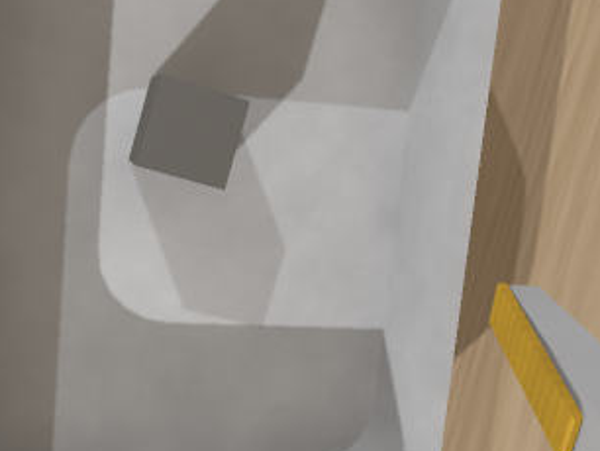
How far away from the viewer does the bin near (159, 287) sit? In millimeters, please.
358 mm
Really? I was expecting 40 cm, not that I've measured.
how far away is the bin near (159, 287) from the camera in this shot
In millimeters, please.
358 mm
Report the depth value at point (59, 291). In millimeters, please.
344 mm
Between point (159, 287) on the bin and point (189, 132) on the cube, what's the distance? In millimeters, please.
85 mm
